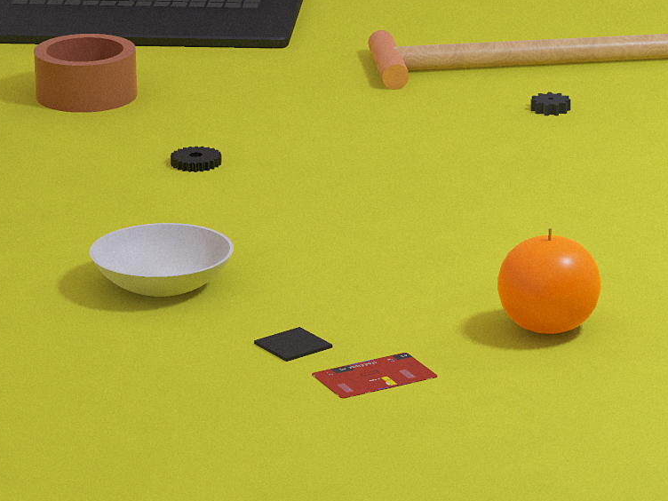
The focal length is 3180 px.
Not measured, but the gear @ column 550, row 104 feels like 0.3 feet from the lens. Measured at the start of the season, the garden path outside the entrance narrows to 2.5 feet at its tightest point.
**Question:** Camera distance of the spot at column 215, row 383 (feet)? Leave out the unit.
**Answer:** 8.2

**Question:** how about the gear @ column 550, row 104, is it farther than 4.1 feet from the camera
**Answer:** yes

